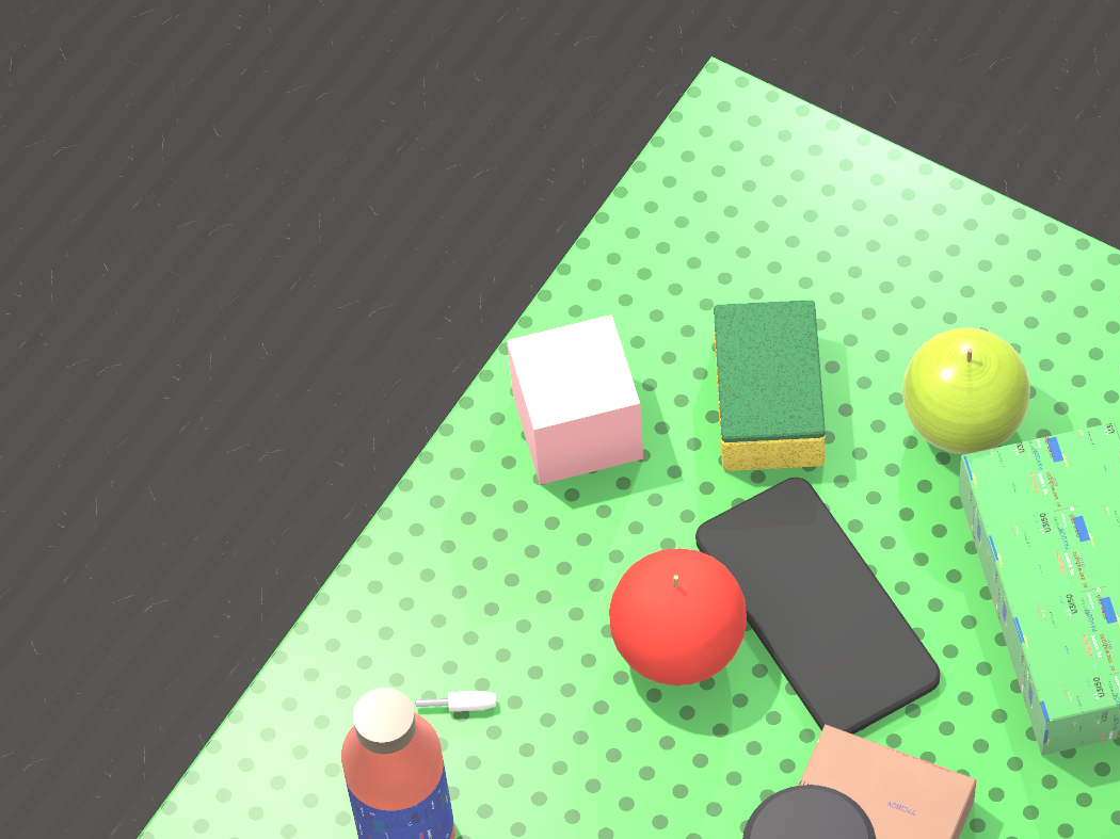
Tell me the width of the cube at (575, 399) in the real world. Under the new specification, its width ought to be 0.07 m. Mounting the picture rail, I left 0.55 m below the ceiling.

0.06 m.

